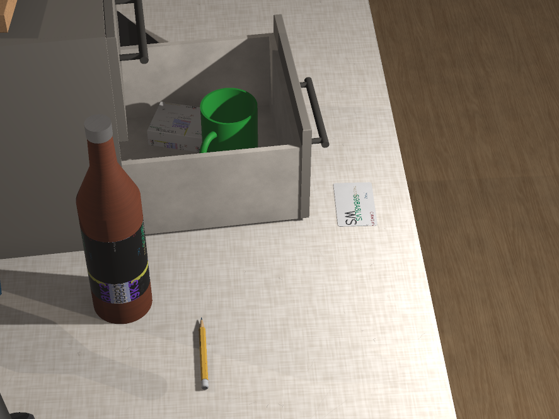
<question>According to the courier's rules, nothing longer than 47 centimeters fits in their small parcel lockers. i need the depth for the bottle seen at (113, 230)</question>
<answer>approx. 133 centimeters</answer>
